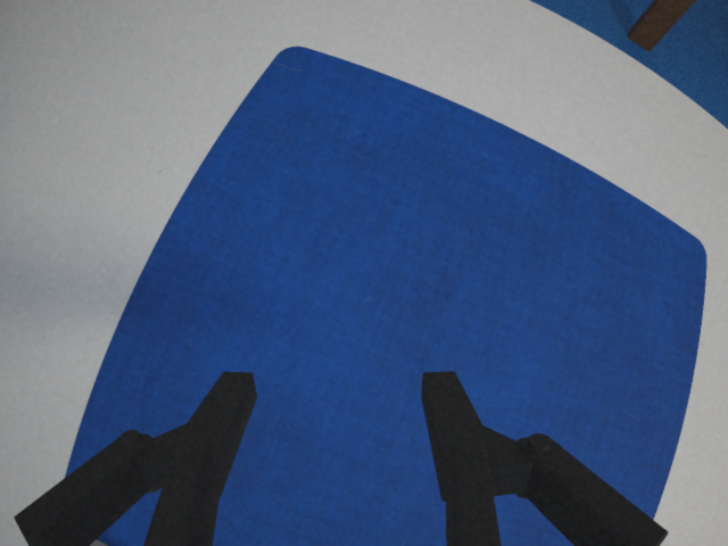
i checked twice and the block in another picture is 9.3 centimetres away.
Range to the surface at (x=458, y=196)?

Approximately 16.6 centimetres

